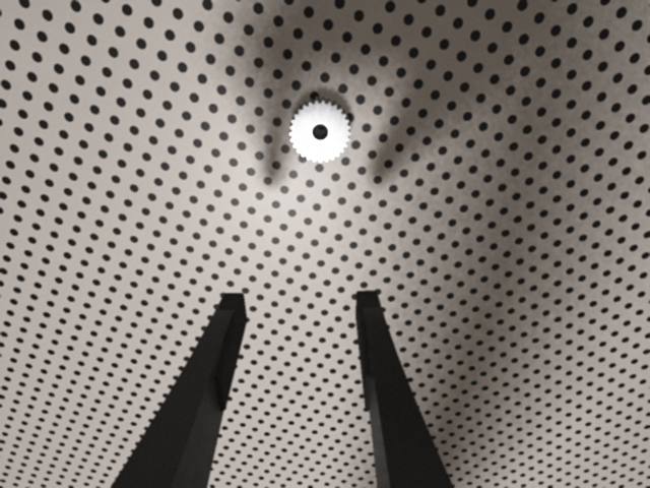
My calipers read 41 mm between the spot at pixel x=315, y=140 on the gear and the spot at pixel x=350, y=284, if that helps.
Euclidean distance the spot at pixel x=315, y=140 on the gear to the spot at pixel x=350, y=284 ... 41 mm
